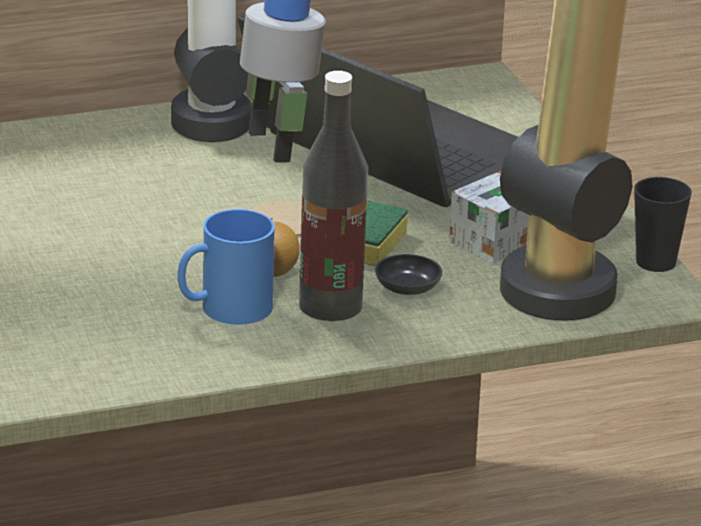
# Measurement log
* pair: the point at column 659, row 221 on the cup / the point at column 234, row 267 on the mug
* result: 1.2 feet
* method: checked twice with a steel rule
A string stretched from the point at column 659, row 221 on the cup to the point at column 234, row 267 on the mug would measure 1.2 feet.
